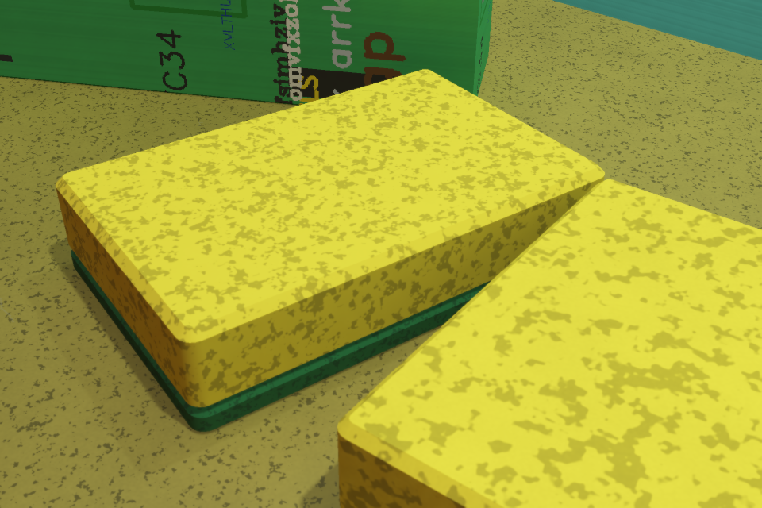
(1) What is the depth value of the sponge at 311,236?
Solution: 7.9 inches
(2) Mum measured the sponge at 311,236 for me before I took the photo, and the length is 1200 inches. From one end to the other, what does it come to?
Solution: 1200 inches can't be right. It looks like about 4.6 inches.
